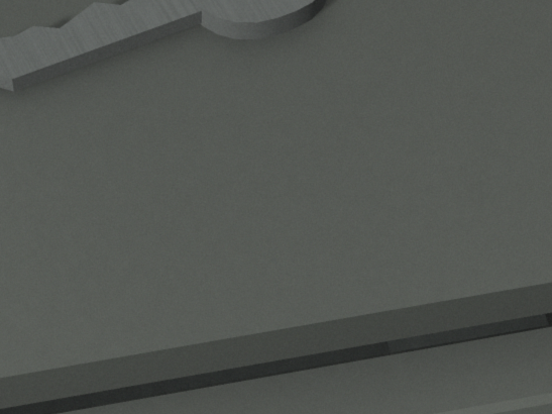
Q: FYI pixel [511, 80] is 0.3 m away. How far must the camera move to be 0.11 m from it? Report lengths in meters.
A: 0.19 m
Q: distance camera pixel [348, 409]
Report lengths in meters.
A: Approx. 0.278 m
